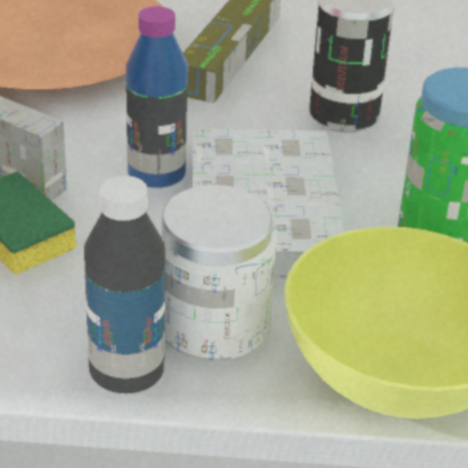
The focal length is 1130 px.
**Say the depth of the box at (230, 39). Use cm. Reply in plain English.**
The z-distance from the camera to the box at (230, 39) is 112.6 centimetres.

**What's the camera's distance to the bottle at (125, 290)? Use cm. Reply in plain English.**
In camera coordinates, the bottle at (125, 290) has a depth of 72.5 centimetres.

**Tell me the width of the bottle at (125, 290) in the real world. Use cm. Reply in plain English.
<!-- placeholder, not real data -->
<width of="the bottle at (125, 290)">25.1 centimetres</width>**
The bottle at (125, 290) measures 5.1 centimetres across.

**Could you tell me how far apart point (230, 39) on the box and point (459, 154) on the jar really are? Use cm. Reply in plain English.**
Taking depth into account, point (230, 39) on the box and point (459, 154) on the jar are 36 centimetres apart.

